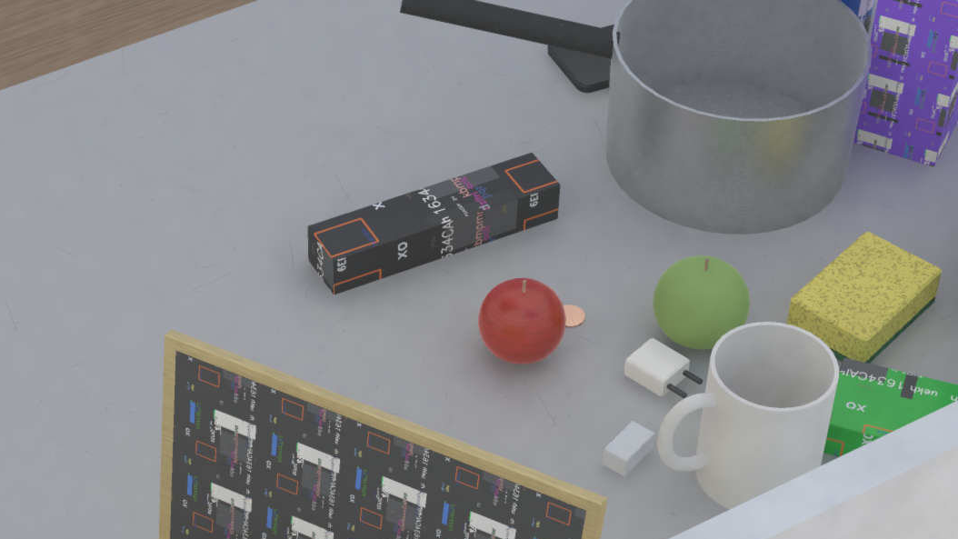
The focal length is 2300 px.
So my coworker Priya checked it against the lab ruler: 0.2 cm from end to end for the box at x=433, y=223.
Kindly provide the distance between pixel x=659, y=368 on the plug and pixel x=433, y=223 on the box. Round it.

About 0.2 m.

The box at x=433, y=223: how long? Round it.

I think there's been a mix-up: it looks like 0.2 m, not 0.2 cm.

